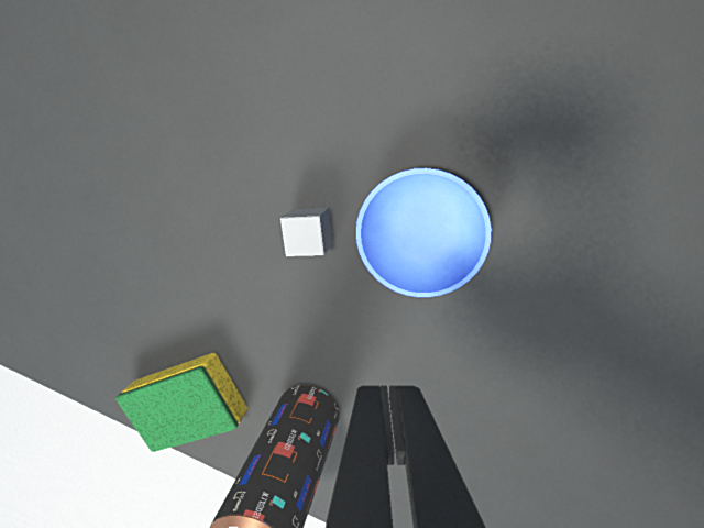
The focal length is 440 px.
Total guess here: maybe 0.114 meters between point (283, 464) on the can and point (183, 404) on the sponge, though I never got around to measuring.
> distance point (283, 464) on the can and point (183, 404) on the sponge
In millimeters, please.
126
